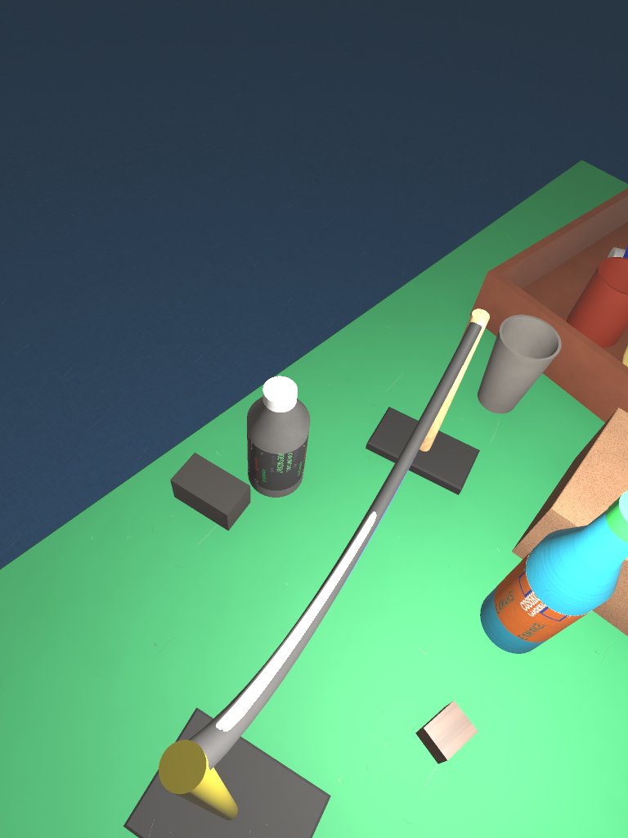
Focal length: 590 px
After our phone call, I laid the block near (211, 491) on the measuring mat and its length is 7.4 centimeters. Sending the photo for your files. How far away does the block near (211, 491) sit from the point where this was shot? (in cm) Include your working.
True size ≈ 7.4 cm (given)
Edges: (179, 470), (243, 511)
Size in pixels = sqrt((243 - 179)^2 + (511 - 470)^2) = 76 px
Distance from the camera = focal length * true size / size in pixels = 590 * 7.4 / 76 = 57.4 cm
